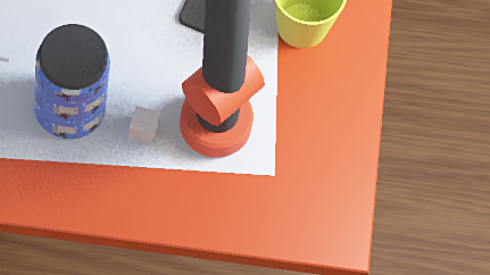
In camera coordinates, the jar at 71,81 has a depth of 3.11 metres.
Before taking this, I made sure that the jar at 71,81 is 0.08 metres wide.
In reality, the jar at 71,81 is 0.08 metres wide.
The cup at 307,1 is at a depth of 3.2 metres.
